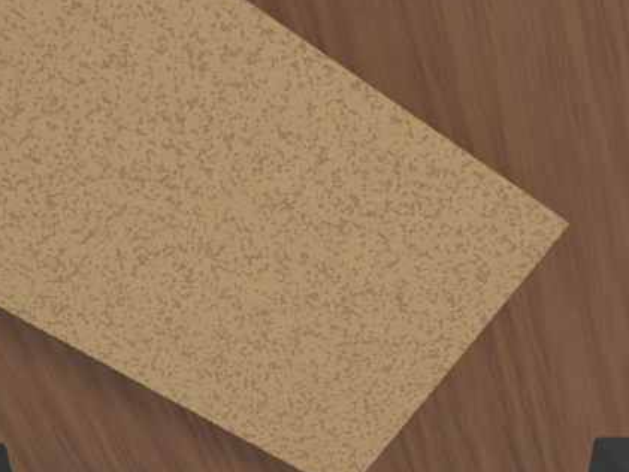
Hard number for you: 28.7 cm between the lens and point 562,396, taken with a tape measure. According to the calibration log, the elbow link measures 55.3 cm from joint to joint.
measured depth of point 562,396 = 28.7 cm.
